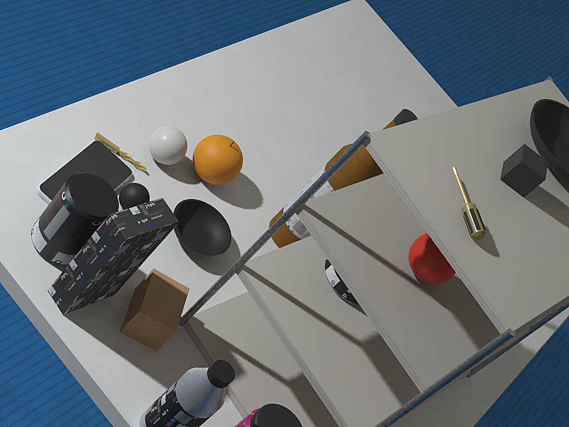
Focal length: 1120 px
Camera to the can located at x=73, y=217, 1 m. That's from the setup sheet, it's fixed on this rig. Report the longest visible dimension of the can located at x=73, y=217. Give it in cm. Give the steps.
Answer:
Distance ~ 100.0 cm (as stated)
Edge pixels: (39, 252), (105, 181)
Size in the image = sqrt((105 - 39)**2 + (252 - 181)**2) = 97 px
Actual size = distance * size in the image / focal length = 100.0 * 97 / 1120 = 8.7 cm
